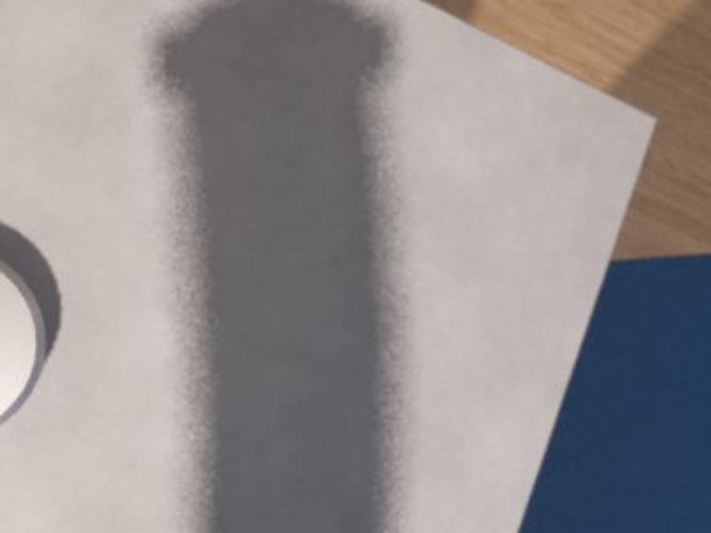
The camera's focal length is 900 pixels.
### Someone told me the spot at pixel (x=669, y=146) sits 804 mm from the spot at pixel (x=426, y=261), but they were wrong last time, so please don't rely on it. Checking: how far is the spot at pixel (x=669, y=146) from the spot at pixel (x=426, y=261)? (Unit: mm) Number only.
1069

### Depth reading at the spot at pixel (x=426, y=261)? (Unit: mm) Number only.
466

